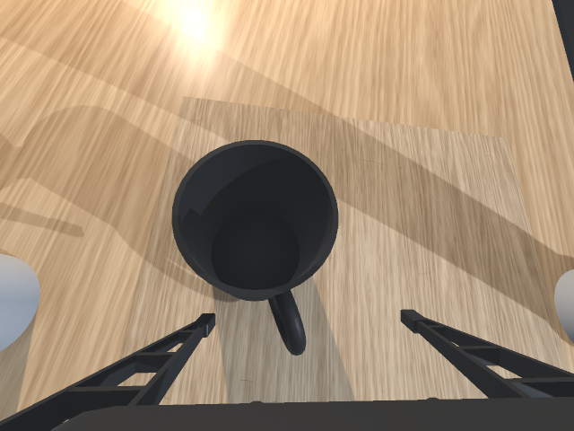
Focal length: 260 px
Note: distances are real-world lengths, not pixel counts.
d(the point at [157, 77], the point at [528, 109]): 0.463 metres
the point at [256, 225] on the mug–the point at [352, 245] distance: 0.094 metres
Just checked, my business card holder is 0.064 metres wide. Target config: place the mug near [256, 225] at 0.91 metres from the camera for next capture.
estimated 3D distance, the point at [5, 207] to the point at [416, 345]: 0.377 metres
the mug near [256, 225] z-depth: 0.244 metres
